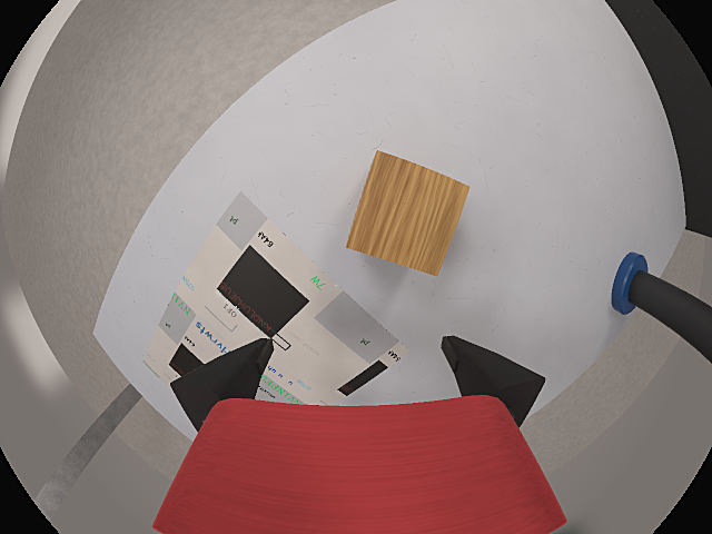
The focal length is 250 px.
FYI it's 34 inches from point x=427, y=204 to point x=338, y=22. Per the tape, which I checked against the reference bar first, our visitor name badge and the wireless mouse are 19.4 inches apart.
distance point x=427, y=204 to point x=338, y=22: 34 inches
